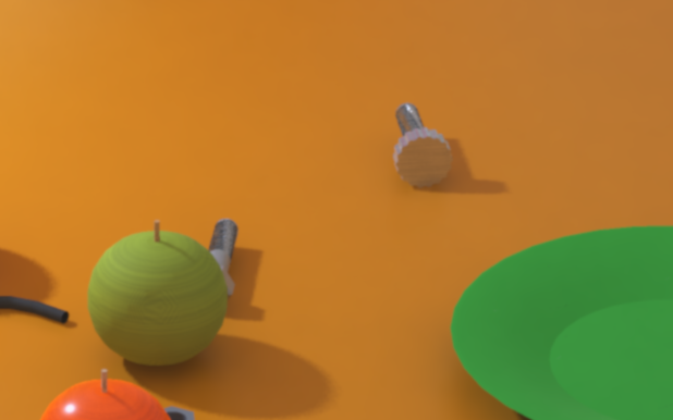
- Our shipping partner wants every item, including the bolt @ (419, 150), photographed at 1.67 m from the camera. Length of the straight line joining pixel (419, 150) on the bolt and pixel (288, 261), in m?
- 0.1 m
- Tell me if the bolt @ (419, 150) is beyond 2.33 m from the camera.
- No
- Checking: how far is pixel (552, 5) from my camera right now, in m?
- 2.08 m
